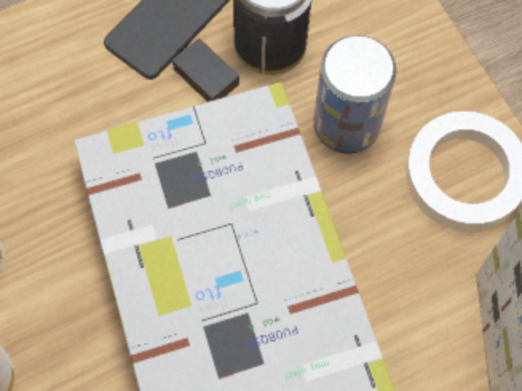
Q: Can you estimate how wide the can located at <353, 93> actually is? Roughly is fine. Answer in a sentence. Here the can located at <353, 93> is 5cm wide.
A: The span of the can located at <353, 93> from edge to edge is 5cm.
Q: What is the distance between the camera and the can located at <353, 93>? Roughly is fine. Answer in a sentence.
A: The depth at the can located at <353, 93> is 74cm.
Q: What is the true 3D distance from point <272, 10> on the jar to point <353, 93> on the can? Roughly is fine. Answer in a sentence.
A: Point <272, 10> on the jar and point <353, 93> on the can are 9cm apart.
